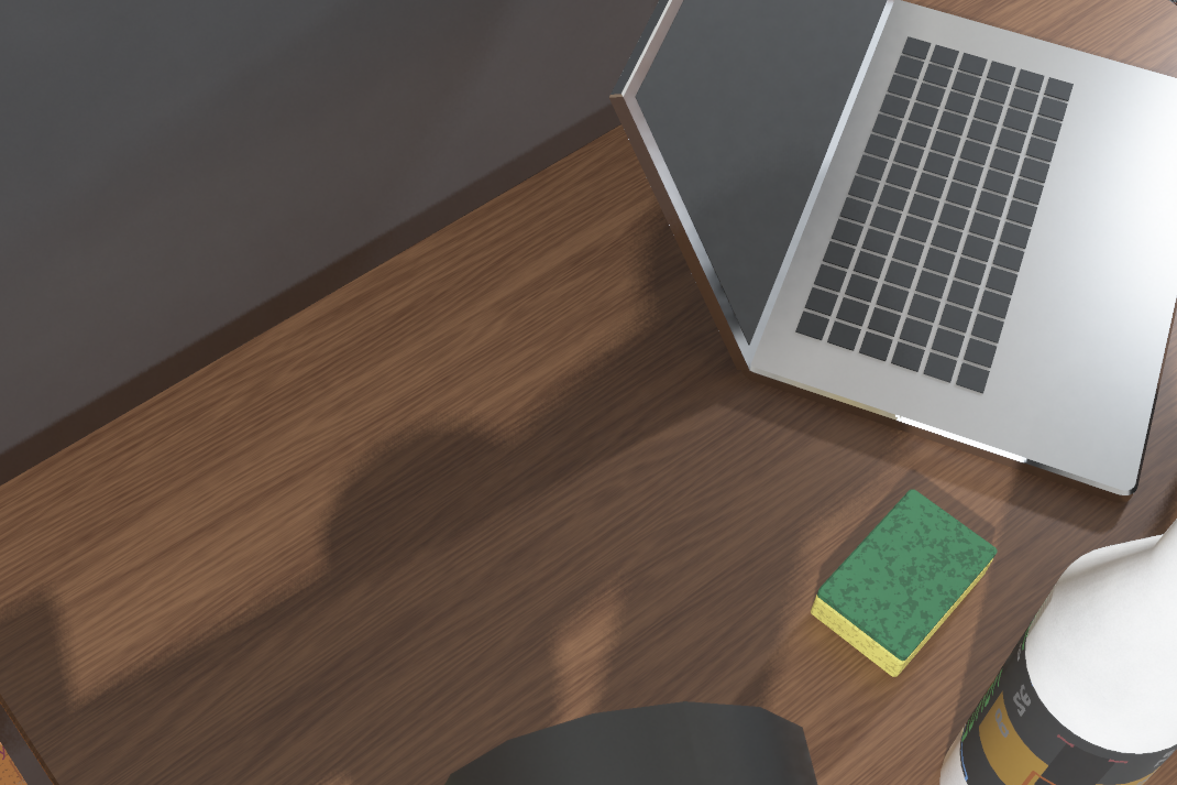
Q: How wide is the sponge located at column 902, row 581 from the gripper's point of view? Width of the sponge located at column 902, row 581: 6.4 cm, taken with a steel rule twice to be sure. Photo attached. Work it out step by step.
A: Real size ≈ 6.4 cm, as given
So the width is 6.4 cm.
